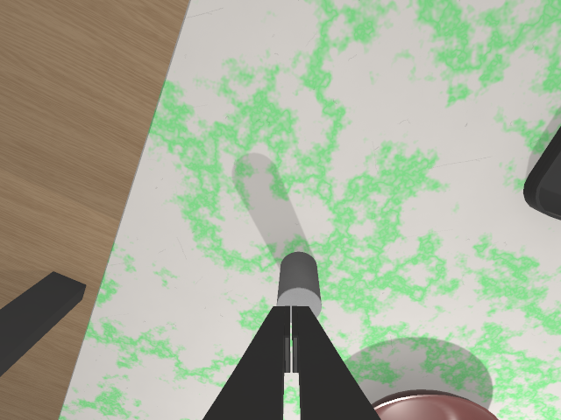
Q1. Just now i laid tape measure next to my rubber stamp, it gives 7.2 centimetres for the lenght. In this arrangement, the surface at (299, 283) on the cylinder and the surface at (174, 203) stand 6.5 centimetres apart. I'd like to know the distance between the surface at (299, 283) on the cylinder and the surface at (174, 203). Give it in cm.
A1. 6.5 centimetres

